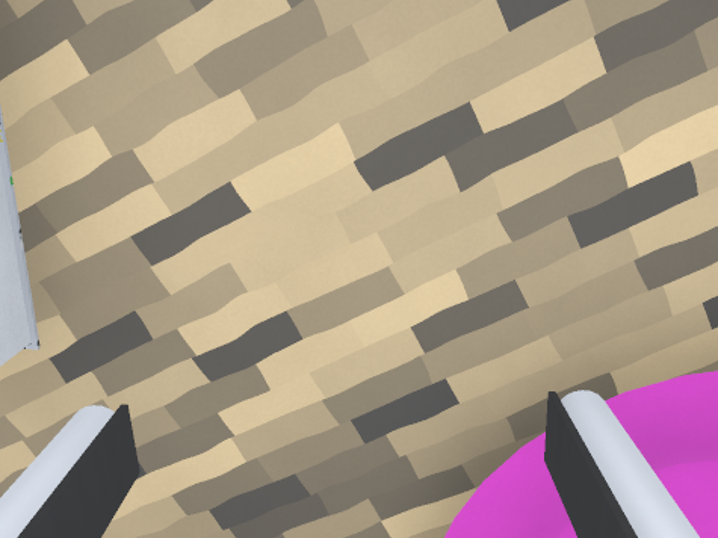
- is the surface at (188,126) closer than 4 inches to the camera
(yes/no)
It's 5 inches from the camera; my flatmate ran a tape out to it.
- no
